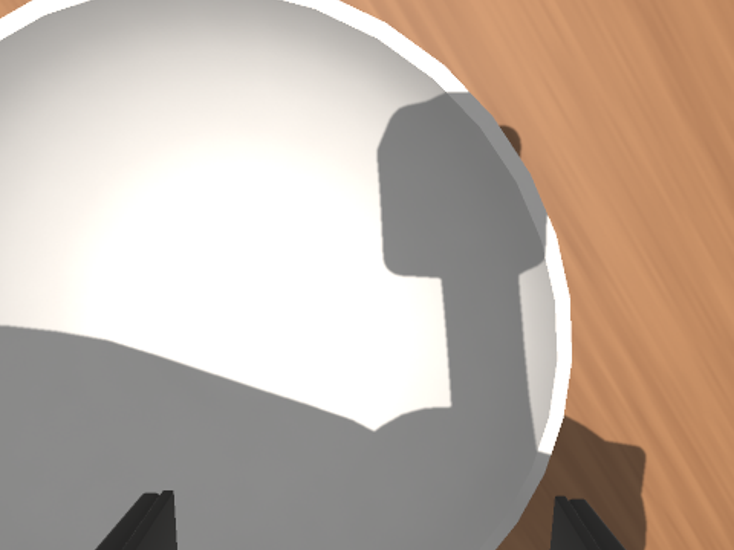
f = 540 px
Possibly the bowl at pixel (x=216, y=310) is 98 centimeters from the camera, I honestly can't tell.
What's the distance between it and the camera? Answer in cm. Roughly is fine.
Around 15 centimeters.

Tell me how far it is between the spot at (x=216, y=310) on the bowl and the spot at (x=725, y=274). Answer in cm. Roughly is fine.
Approximately 14 centimeters.

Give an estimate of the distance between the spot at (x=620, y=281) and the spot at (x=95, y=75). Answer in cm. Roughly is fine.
approx 14 centimeters

